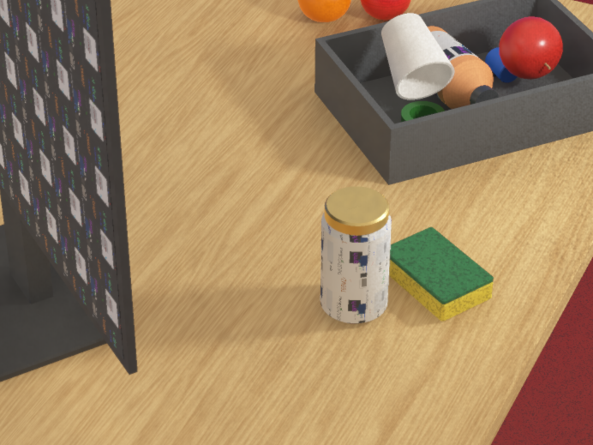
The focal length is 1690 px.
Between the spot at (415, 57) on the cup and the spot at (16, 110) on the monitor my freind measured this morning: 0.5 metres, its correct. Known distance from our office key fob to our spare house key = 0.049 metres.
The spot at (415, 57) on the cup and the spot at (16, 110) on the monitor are 0.5 metres apart.
